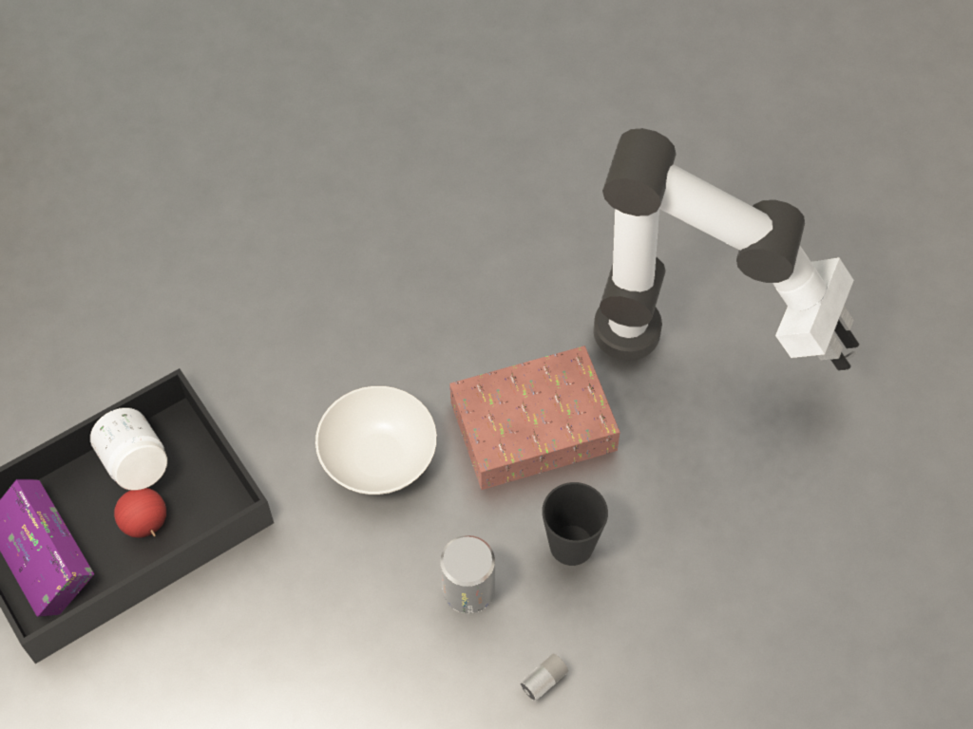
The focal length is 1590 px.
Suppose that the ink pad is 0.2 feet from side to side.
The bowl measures 0.6 feet across.
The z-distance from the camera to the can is 7 feet.
